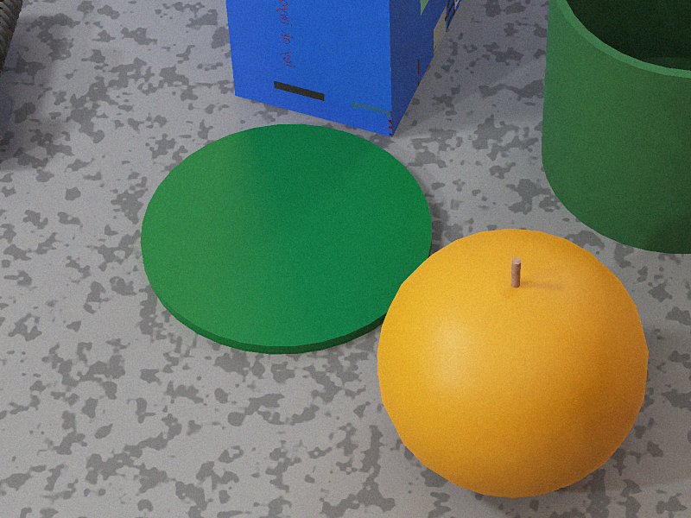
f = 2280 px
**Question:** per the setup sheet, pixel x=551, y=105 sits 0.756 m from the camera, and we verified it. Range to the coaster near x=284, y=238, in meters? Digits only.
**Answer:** 0.766

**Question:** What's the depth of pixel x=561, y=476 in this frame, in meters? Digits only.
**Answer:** 0.667

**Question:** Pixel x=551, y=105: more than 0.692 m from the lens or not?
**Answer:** yes

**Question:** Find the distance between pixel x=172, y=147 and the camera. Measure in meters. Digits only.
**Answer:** 0.8

